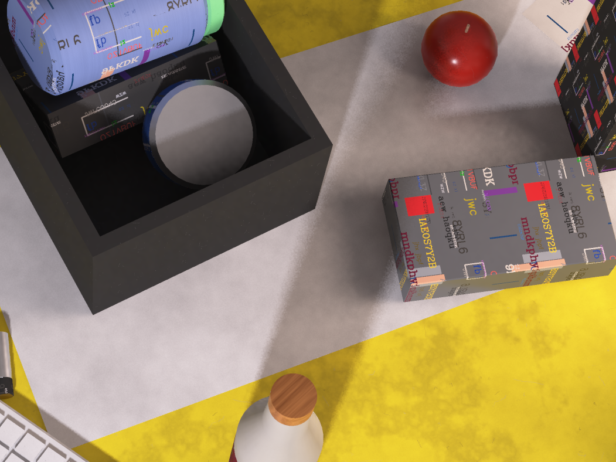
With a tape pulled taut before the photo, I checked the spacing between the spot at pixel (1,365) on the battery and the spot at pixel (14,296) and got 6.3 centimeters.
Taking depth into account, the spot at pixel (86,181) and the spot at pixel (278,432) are 35 centimeters apart.
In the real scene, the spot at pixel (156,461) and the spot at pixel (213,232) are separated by 17.8 centimeters, point to point.
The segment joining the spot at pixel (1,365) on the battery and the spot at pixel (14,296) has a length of 6.3 centimeters.
